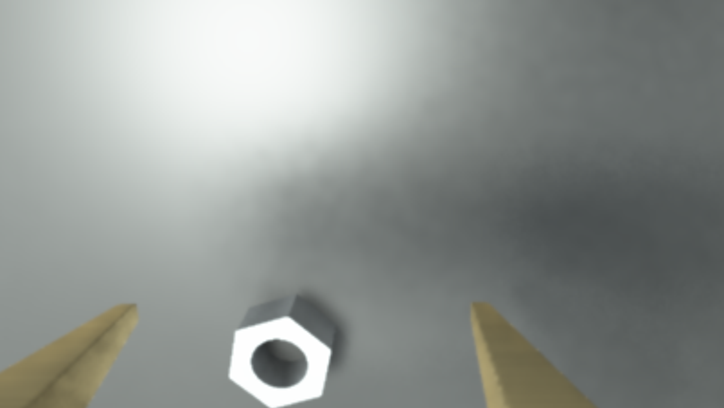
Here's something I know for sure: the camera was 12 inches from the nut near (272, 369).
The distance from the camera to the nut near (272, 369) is 12 inches.
